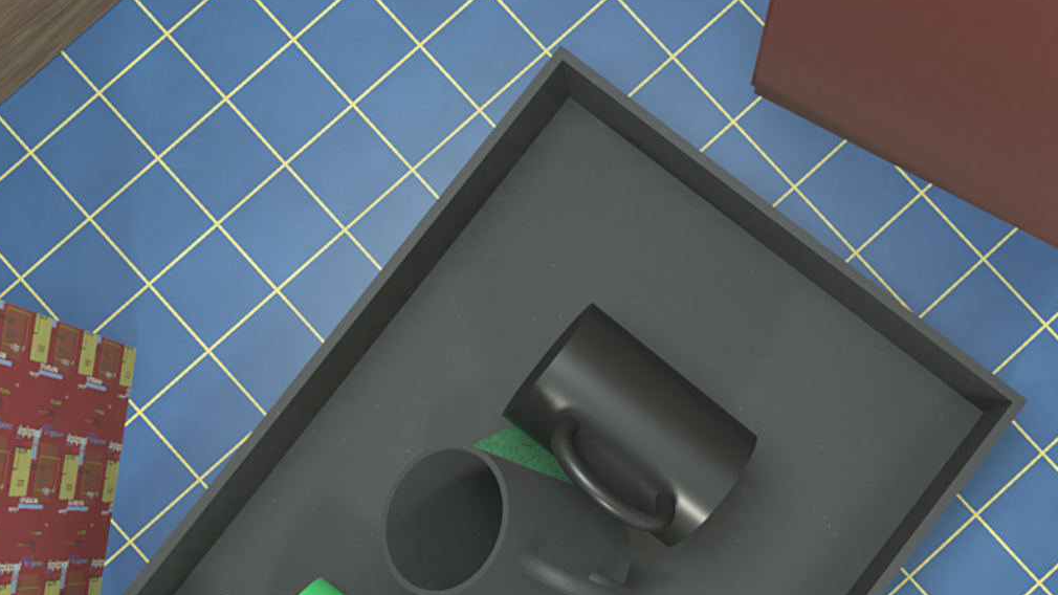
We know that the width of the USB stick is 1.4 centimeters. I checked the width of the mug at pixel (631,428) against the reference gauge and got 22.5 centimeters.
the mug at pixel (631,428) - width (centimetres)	22.5
